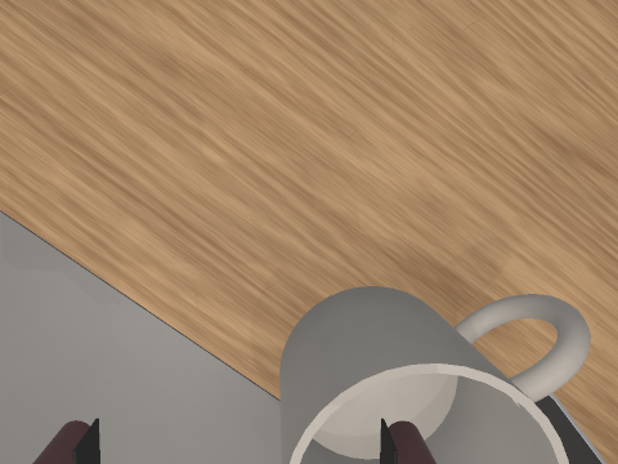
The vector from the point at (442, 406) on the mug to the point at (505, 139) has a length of 129 mm.
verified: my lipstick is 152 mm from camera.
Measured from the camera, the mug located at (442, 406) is 268 mm away.
